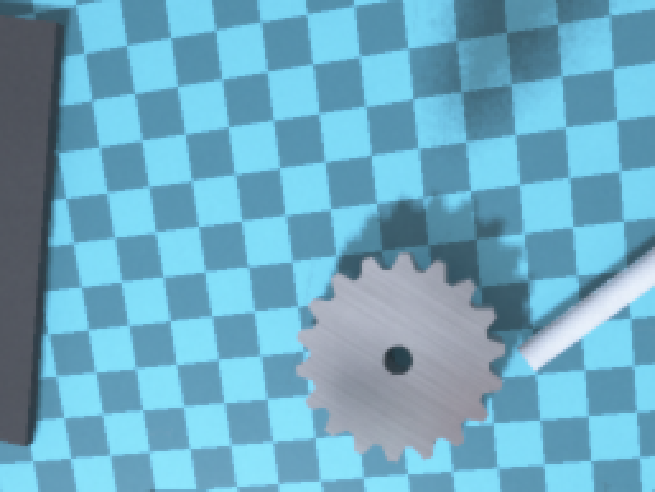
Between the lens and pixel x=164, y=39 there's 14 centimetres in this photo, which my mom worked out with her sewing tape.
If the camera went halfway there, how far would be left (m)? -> It works out to 0.07 m.
